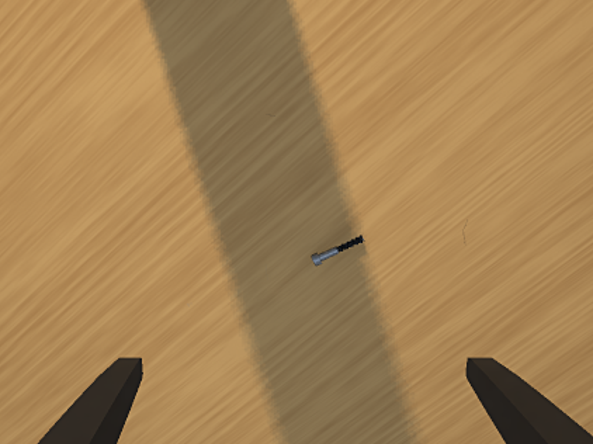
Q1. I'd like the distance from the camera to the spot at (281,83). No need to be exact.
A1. 0.23 meters

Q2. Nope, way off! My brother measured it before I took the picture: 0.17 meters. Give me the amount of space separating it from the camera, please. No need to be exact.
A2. 0.17 meters

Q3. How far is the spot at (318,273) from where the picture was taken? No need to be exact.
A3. 0.19 meters

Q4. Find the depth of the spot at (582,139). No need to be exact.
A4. 0.18 meters

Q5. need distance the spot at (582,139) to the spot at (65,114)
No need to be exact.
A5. 0.17 meters

